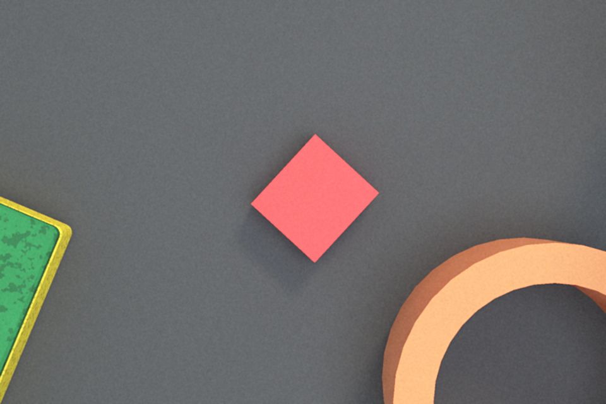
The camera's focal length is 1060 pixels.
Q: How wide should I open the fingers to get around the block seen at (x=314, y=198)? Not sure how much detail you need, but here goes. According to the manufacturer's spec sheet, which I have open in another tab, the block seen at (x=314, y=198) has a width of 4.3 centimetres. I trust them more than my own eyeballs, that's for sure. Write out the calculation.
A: Physical span ≈ 4.3 cm, as given
Answer: 4.3 cm
